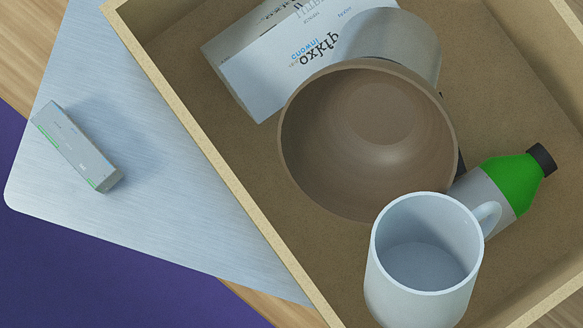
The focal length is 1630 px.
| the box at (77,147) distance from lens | 1.4 m |
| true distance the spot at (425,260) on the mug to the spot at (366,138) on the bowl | 0.1 m |
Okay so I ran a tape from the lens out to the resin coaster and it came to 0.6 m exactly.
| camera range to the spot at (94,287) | 2.3 m |
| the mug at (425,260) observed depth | 1.3 m |
